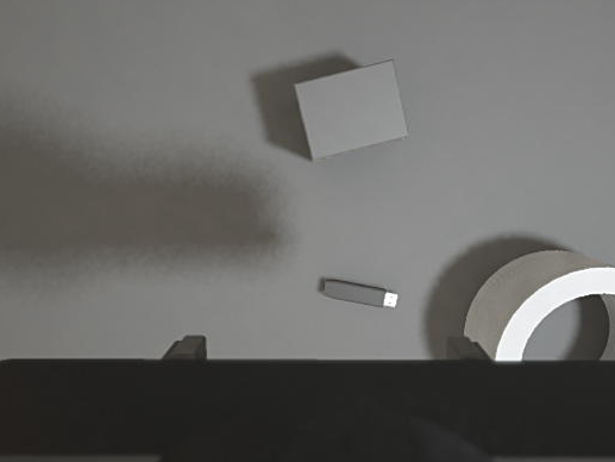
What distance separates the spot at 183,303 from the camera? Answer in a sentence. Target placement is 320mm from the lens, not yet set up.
It's about 274mm away.
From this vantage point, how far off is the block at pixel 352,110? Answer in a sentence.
I'd estimate 217mm.
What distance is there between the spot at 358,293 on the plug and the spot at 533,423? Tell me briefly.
188mm
